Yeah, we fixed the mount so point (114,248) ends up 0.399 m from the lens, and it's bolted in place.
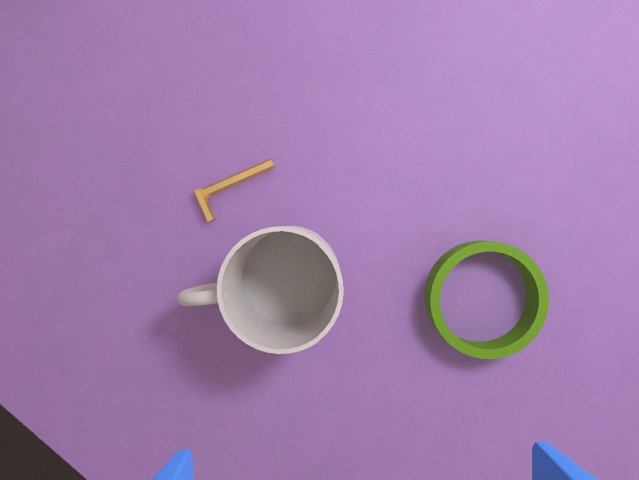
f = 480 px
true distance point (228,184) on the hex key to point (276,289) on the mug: 0.093 m.
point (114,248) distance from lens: 0.399 m.
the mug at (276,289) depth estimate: 0.394 m.
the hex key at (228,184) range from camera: 0.388 m.
